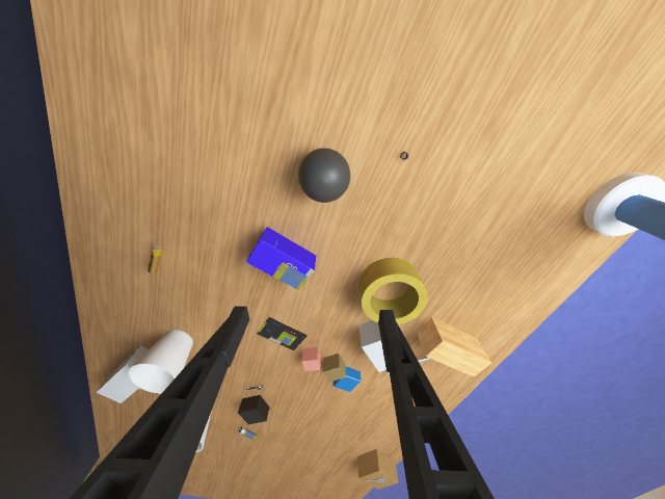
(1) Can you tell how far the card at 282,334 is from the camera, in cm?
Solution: 51.8 cm
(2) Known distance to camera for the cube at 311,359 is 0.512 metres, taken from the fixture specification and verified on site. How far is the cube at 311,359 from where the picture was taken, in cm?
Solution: 51.2 cm
